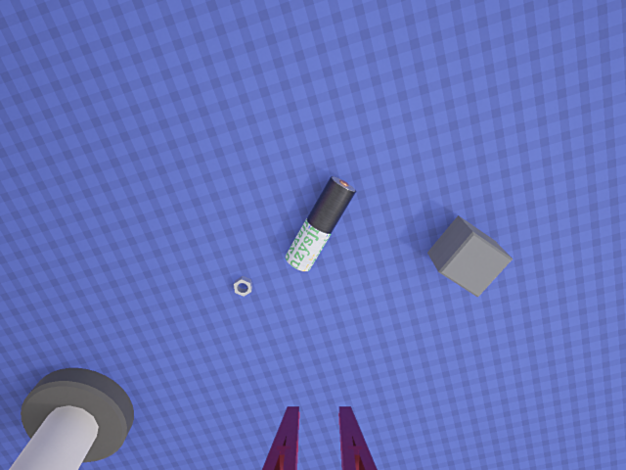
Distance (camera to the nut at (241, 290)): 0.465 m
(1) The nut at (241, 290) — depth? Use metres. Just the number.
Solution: 0.465
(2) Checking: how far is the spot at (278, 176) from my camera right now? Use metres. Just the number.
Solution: 0.426
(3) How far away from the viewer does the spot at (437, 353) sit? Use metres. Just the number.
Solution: 0.498
